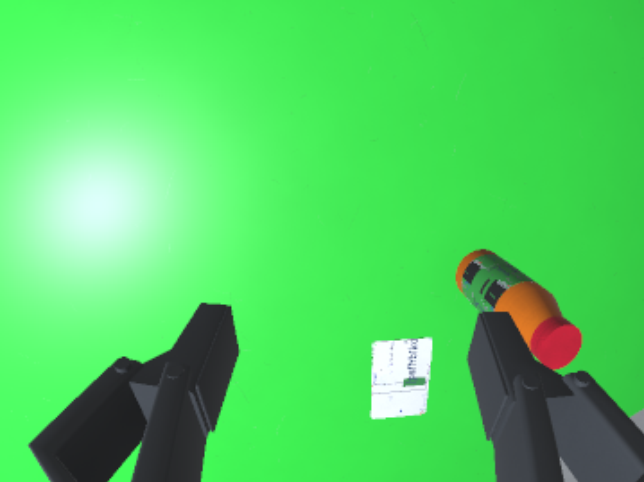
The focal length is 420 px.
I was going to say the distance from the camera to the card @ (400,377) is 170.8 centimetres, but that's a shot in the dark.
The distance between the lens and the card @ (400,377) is 36.5 centimetres.
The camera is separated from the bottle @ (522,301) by 24.2 centimetres.
